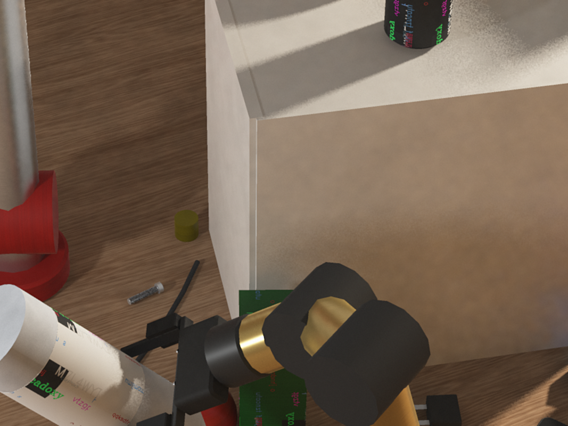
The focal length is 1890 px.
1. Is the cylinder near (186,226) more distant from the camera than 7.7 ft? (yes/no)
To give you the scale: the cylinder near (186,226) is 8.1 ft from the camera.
yes
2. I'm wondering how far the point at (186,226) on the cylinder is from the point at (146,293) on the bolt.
I get 0.4 ft.
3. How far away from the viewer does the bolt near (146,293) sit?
Depth: 7.9 ft.
